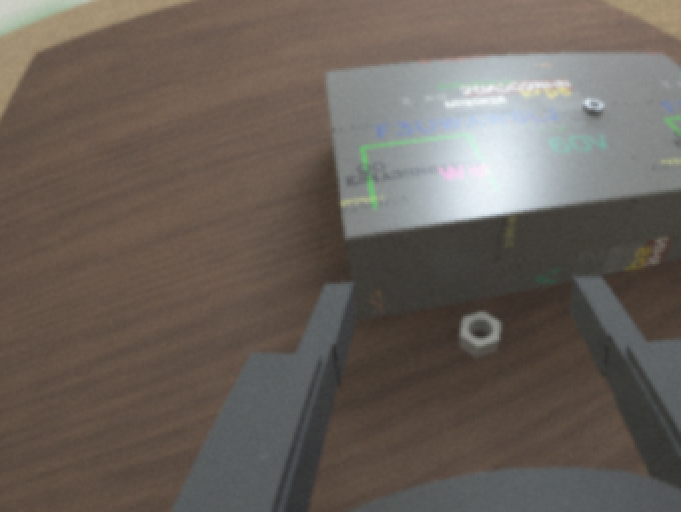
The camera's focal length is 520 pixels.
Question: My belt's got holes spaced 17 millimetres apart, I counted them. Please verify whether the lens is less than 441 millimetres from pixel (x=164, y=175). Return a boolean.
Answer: true

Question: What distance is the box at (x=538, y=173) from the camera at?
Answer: I'd estimate 209 millimetres.

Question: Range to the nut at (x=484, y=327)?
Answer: Roughly 214 millimetres.

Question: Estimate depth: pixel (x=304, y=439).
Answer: It's 109 millimetres away.

